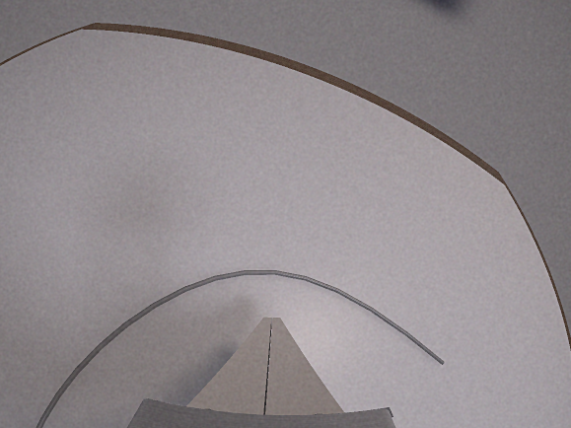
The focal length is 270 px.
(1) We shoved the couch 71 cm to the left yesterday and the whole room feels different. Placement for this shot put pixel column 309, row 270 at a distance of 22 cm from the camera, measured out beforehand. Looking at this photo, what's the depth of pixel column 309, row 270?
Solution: 22 cm.
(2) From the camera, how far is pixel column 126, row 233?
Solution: 18.5 cm.
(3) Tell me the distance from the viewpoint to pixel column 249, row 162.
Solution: 28.7 cm.
